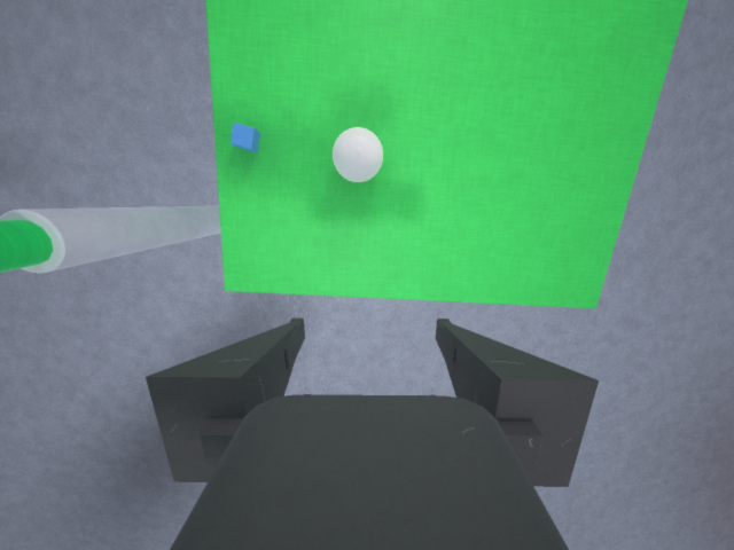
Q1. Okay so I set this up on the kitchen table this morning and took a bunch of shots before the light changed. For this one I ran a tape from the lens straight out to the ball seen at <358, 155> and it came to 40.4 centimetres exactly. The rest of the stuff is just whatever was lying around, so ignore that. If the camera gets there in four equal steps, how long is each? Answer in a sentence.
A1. Going by the figure you gave, it's 10.1 centimetres.

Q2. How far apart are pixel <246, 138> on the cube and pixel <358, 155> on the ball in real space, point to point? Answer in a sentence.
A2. The vector from pixel <246, 138> on the cube to pixel <358, 155> on the ball has a length of 18.7 centimetres.

